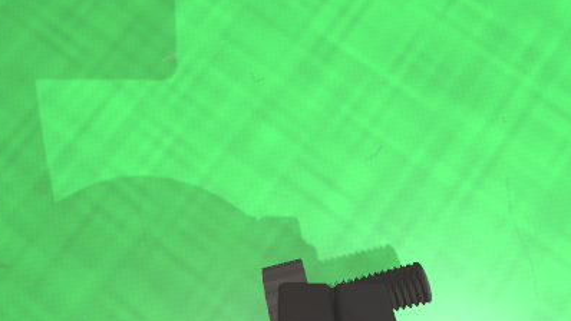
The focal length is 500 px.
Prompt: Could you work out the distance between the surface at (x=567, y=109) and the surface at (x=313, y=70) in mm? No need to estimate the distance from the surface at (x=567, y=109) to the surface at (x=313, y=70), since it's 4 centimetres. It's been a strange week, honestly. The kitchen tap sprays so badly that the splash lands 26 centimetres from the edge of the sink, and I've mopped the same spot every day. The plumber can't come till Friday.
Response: 40mm.

